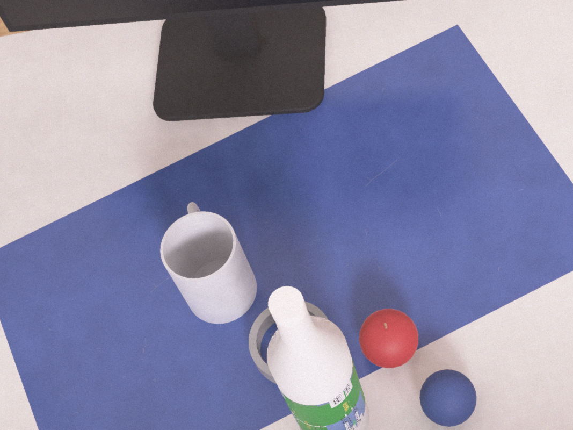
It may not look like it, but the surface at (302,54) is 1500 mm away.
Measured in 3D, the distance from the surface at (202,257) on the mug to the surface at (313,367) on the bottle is 346 mm.
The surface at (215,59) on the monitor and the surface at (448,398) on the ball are 587 mm apart.
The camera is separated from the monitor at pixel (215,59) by 1521 mm.
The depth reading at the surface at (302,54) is 1500 mm.
